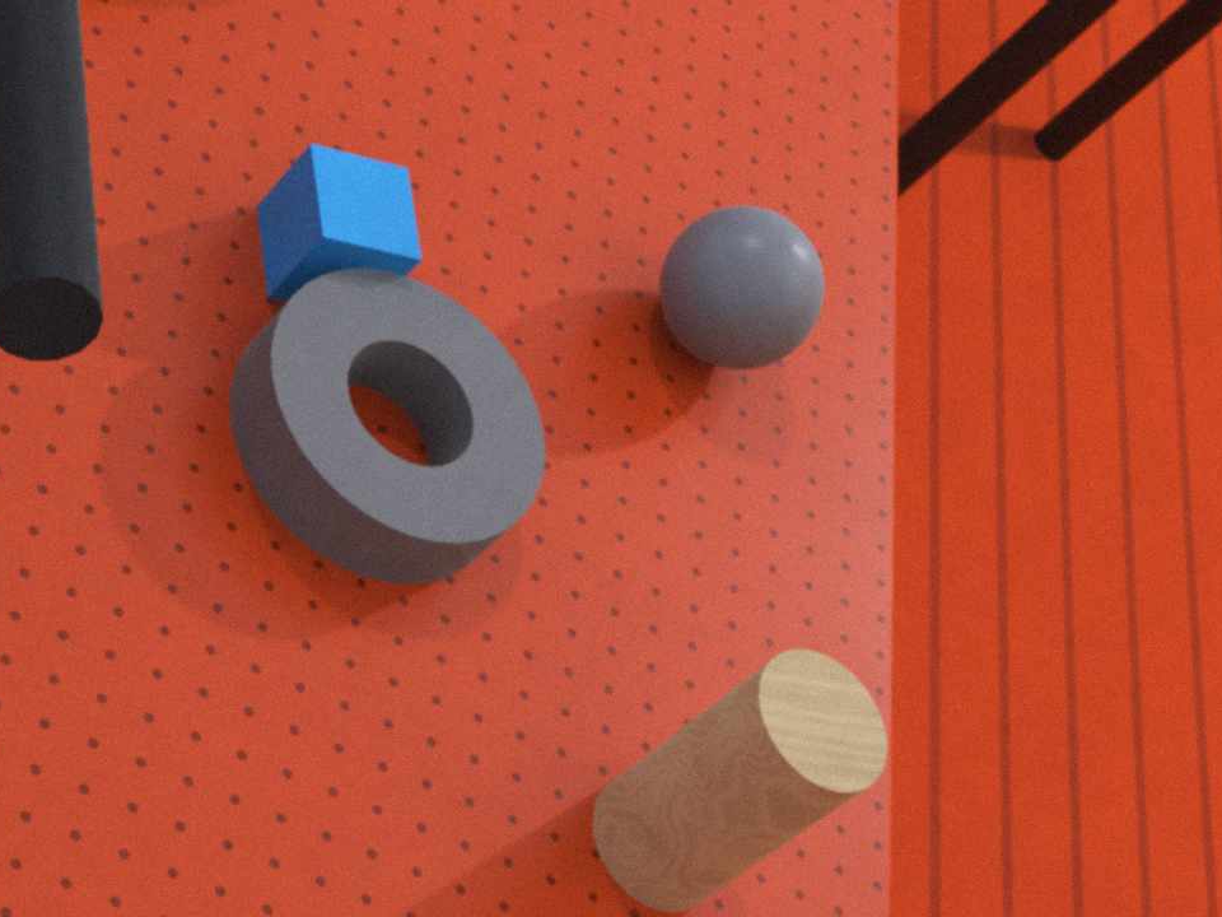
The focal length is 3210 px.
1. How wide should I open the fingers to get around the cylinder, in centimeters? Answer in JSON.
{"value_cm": 3.2}
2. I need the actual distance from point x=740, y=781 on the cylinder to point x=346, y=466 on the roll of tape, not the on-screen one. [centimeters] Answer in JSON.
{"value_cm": 10.7}
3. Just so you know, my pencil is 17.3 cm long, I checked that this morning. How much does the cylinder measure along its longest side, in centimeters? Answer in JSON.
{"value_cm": 6.9}
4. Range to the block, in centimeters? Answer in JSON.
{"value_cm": 70.9}
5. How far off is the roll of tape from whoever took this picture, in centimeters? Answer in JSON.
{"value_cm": 68.2}
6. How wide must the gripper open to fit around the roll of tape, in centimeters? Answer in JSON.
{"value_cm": 6.8}
